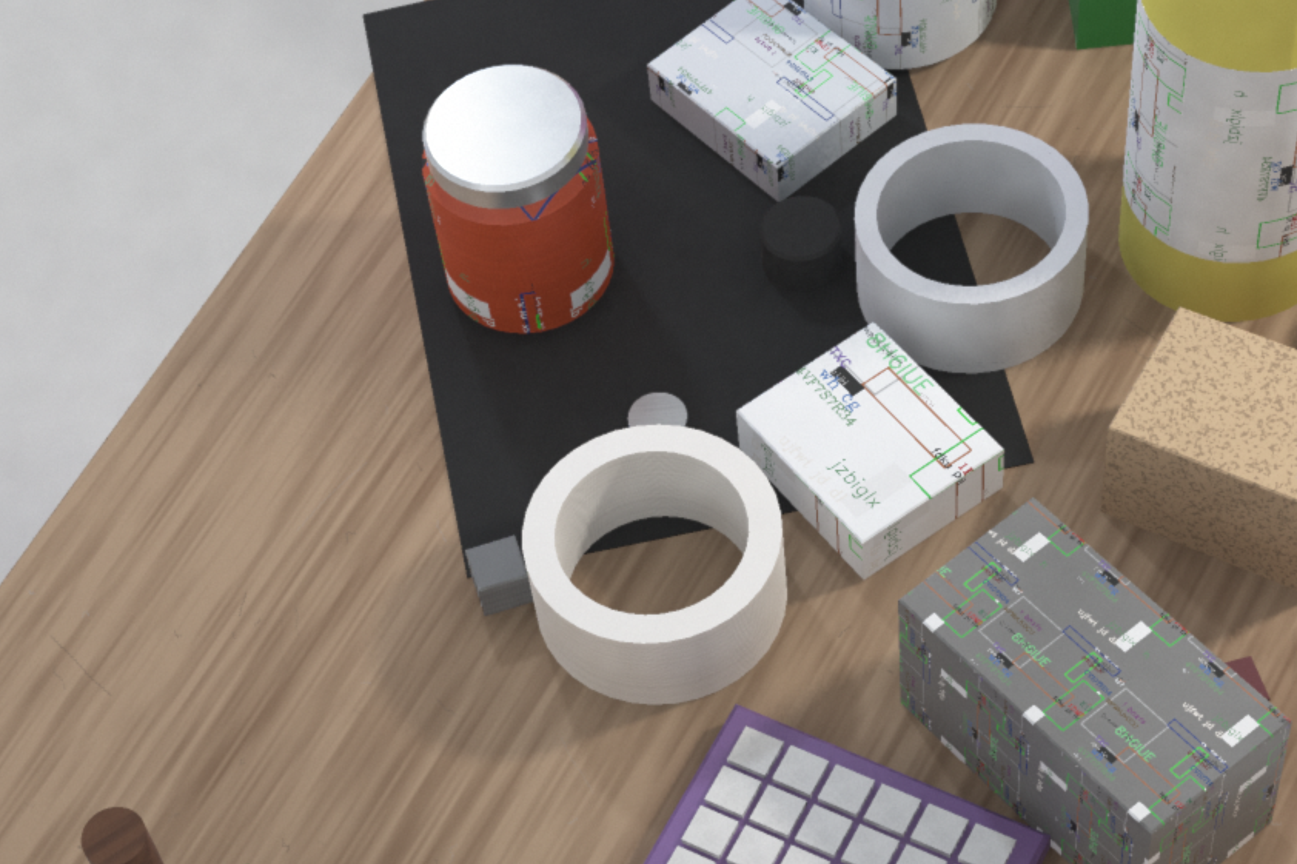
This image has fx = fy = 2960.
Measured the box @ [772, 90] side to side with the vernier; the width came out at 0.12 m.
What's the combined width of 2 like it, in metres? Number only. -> 0.24
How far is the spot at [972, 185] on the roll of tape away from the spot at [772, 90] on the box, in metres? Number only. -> 0.13
